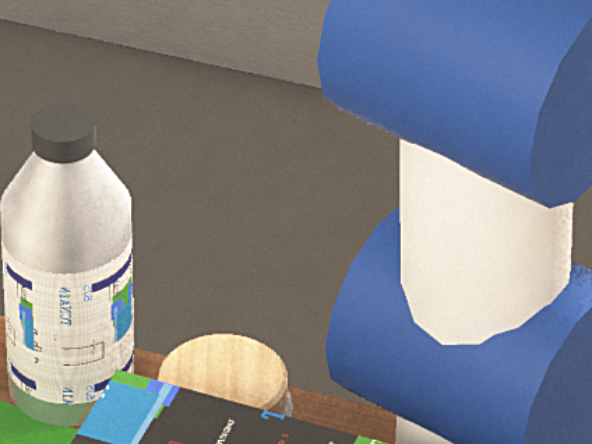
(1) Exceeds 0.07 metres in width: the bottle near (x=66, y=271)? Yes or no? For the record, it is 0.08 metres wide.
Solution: Yes
